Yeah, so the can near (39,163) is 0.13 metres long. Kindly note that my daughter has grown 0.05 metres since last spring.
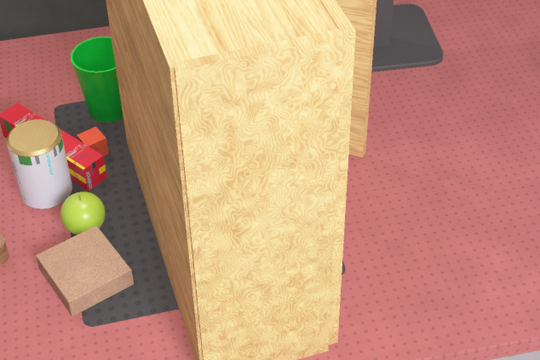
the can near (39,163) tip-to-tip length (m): 0.13
